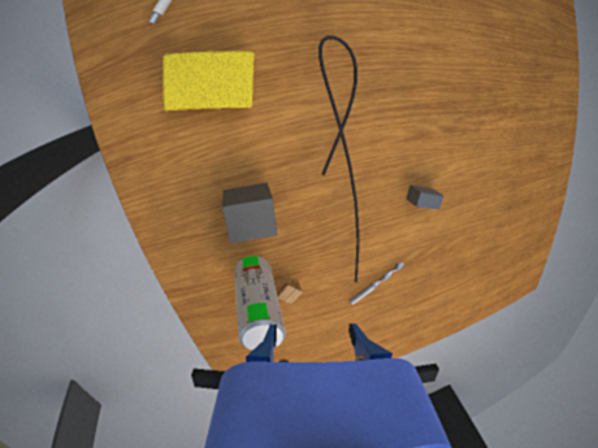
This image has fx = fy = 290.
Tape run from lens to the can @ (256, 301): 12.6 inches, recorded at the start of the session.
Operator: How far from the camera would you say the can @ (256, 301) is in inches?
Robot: 12.6
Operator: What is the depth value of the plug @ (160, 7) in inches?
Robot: 9
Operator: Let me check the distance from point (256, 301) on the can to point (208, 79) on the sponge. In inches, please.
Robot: 9.6
